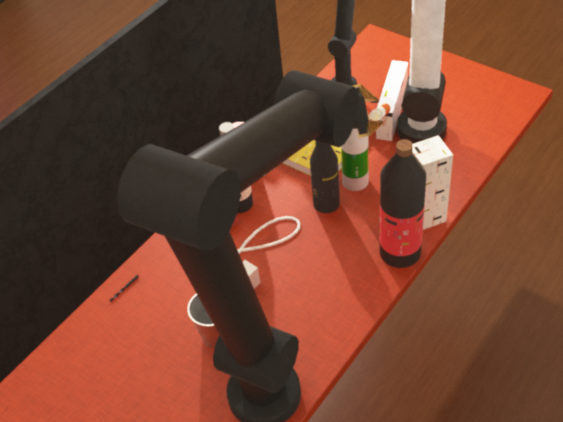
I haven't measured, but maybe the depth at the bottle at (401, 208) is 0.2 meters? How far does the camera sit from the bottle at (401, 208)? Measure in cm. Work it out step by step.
Actual size ≈ 8.5 cm
Edges: (380, 202), (424, 205)
Size in pixels = √((424 − 380)² + (205 − 202)²) = 44 px
Focal length ≈ 840 px
Distance = focal length × actual size ÷ size in pixels = 840 × 8.5 ÷ 44 = 162.3 cm
